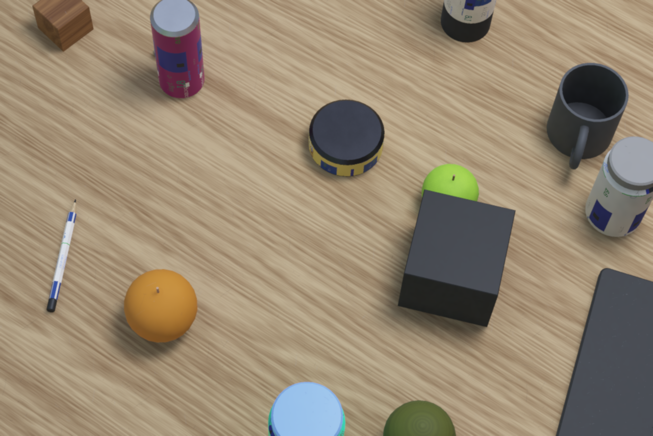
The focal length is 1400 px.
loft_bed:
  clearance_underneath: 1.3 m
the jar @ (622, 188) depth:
1.47 m
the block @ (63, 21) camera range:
1.61 m
